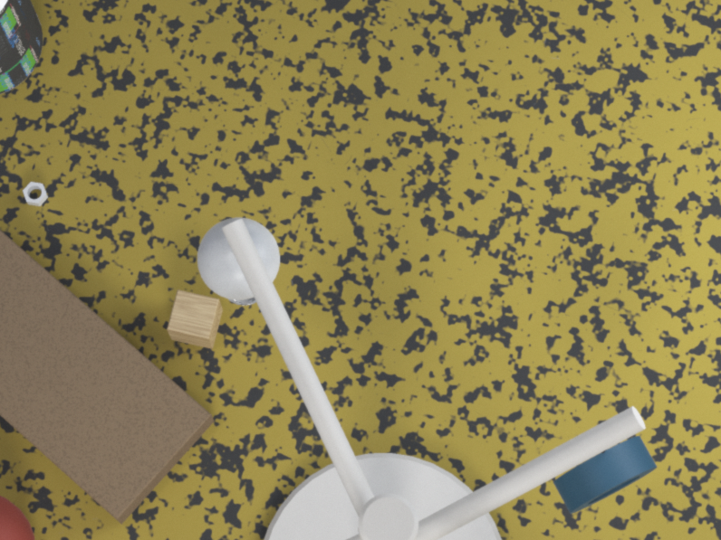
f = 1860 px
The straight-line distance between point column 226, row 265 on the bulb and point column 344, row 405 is 196 mm.
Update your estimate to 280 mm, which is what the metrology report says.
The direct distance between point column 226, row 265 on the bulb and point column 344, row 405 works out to 280 mm.
